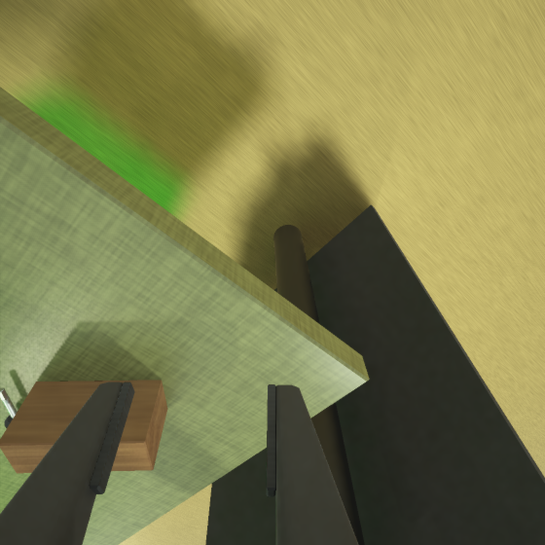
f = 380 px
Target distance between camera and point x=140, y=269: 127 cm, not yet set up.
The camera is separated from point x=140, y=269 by 24 cm.
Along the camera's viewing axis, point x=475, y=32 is 91.2 cm out.
